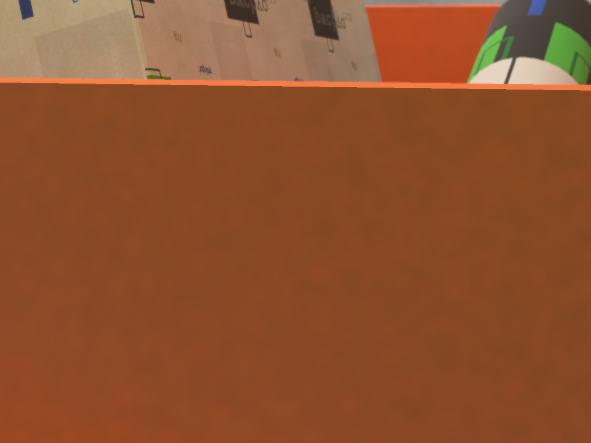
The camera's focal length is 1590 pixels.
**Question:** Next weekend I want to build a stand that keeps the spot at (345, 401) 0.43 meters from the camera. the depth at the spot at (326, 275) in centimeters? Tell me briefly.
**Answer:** 38.8 cm.

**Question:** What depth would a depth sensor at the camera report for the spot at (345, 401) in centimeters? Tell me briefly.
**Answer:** 39.3 cm, roughly.

